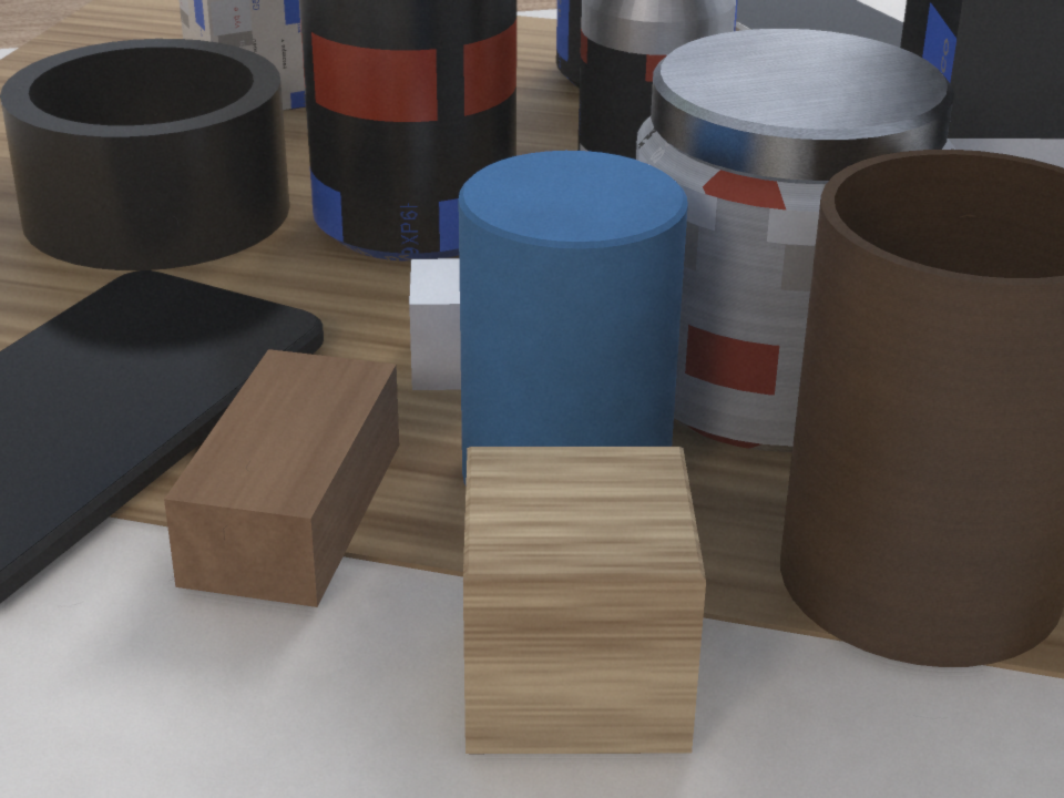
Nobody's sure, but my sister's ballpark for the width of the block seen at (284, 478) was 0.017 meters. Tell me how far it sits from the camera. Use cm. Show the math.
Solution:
True size ~ 4.5 cm
Opposite edges: (208, 436), (363, 515)
Size in the image = sqrt((363 - 208)**2 + (515 - 436)**2) = 174 px
Focal length ~ 1630 px
Distance from the camera = focal length * true size / size in the image = 1630 * 4.5 / 174 = 42.2 cm
